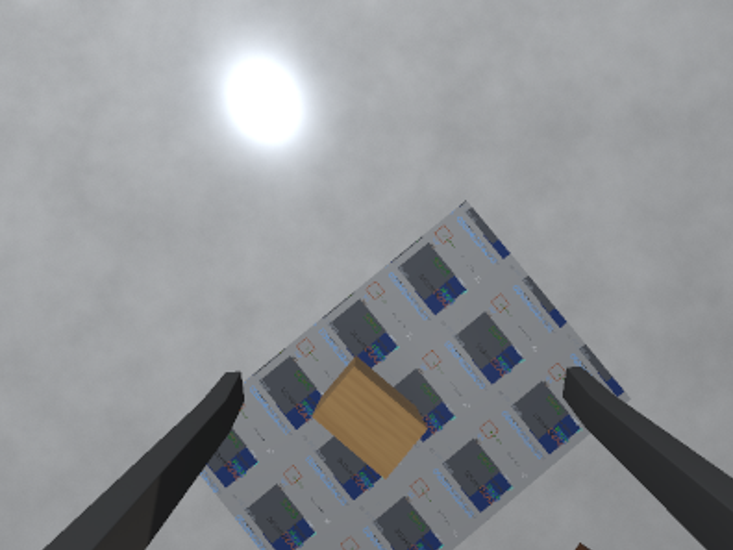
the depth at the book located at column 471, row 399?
Looks like 0.278 m.
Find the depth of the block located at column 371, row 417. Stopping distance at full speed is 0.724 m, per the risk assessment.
0.226 m or so.
